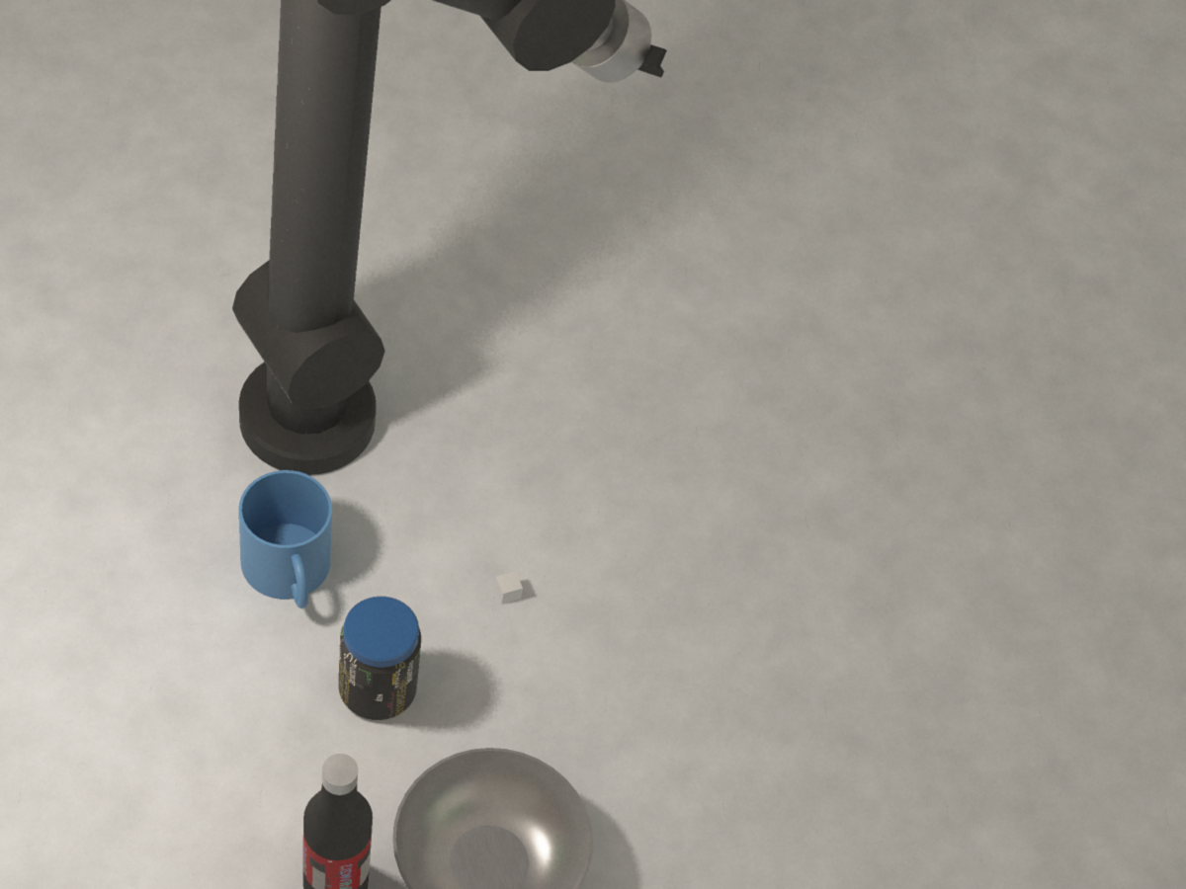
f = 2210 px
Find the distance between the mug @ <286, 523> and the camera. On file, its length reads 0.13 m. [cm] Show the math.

Real size = 13.0 cm (given)
Endpoints: (285, 470), (285, 599)
Size in pixels = 599 - 470 = 129 px
Depth = focal length * real size / size in pixels = 2210 * 13.0 / 129 = 222.7 cm
